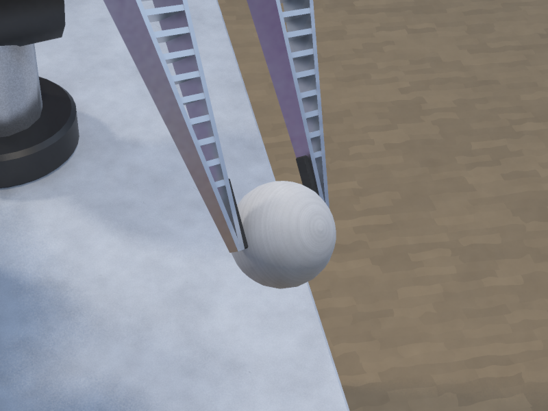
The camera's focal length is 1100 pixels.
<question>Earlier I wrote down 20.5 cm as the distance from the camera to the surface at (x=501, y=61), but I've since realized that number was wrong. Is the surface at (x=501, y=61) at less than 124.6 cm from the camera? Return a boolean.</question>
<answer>False</answer>
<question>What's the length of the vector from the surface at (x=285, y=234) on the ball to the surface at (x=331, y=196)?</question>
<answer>197.2 cm</answer>
